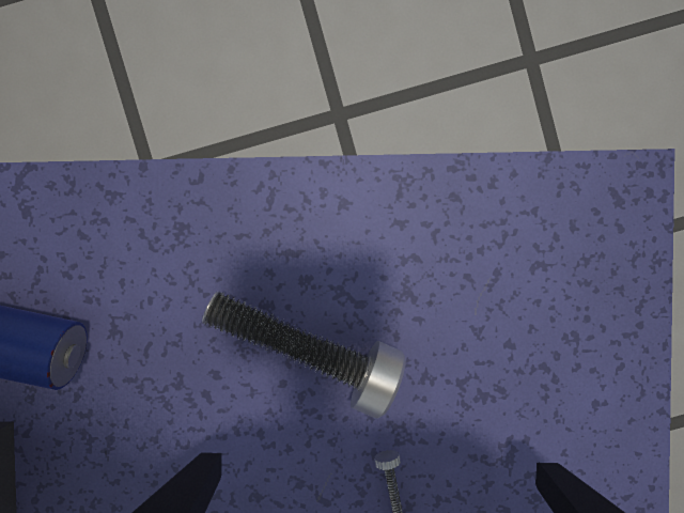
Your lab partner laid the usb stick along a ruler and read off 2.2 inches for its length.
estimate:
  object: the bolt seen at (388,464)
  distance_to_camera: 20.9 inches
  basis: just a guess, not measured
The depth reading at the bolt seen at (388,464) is 5.4 inches.
